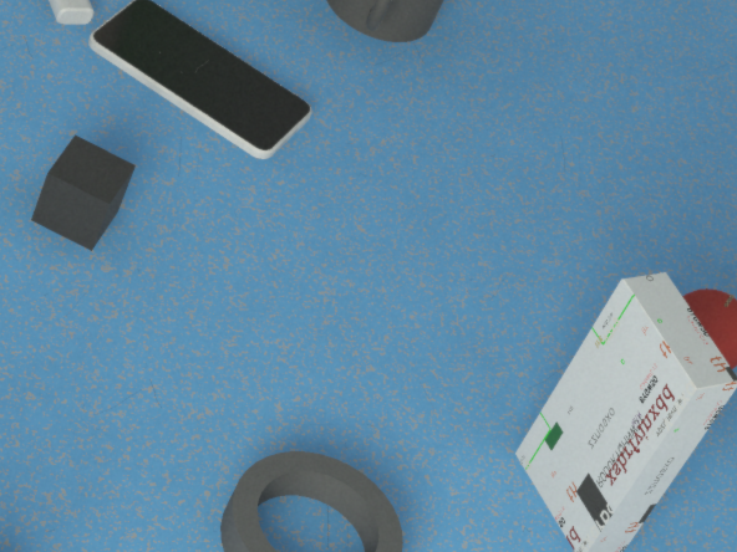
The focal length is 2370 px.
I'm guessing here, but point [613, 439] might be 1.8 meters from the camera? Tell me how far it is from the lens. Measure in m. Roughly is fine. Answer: 1.4
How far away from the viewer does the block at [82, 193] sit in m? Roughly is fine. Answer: 1.5
